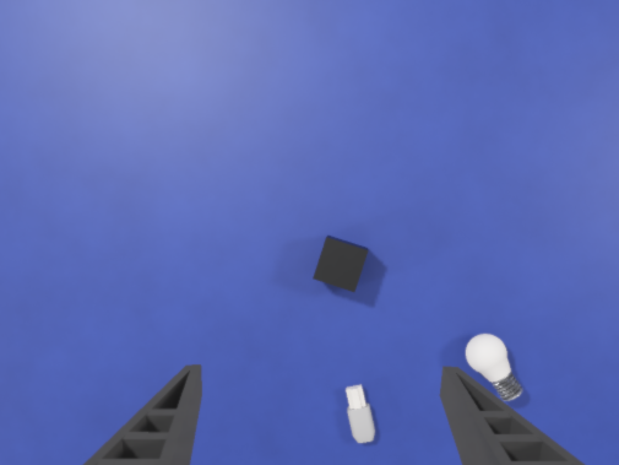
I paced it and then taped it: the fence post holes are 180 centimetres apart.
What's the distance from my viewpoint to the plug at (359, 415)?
47.7 centimetres
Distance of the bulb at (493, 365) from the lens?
45.4 centimetres
